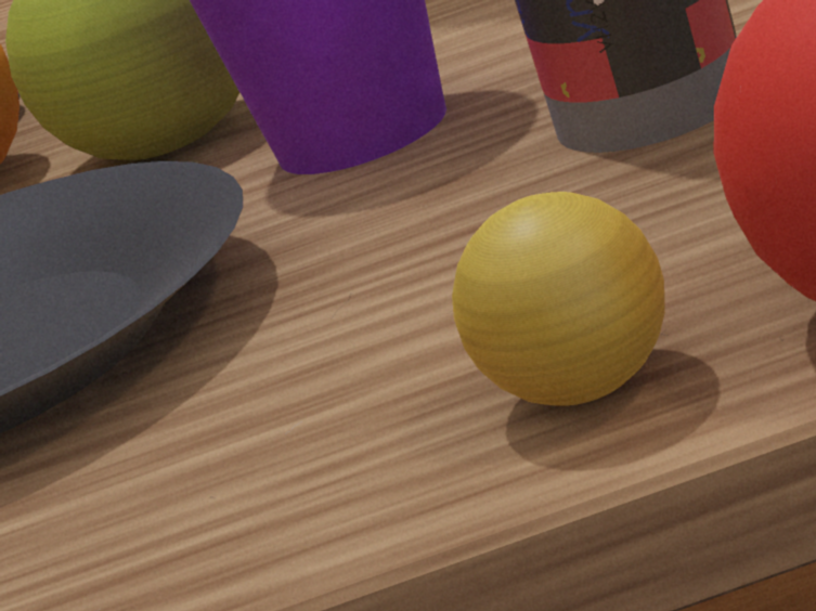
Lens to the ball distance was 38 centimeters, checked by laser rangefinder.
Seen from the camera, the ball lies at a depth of 38 centimeters.
